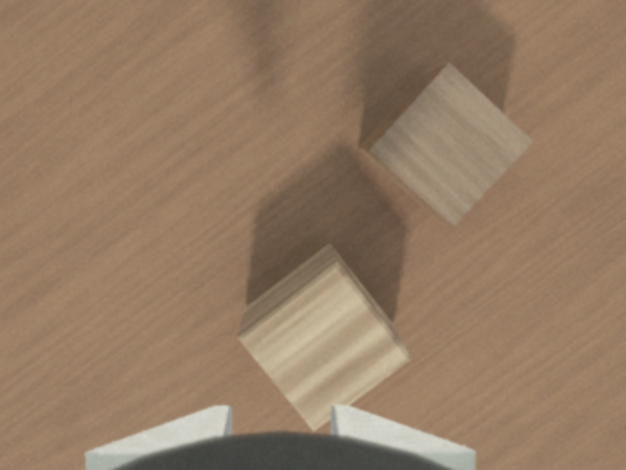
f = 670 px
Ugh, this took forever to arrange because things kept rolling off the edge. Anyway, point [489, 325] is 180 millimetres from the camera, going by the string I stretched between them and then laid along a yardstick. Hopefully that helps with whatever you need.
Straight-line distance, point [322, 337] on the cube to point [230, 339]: 37 millimetres.
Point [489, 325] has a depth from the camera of 180 millimetres.
